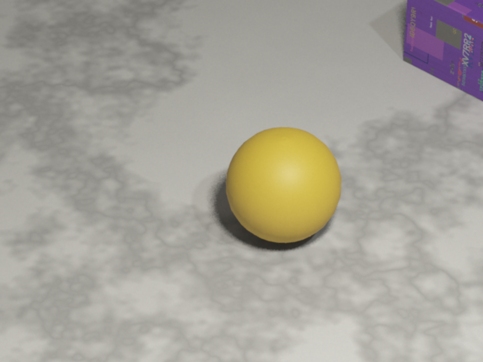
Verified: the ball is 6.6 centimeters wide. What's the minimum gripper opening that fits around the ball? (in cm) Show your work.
Actual span = 6.6 cm (your figure)
No estimate is needed, so the answer is 6.6 cm.
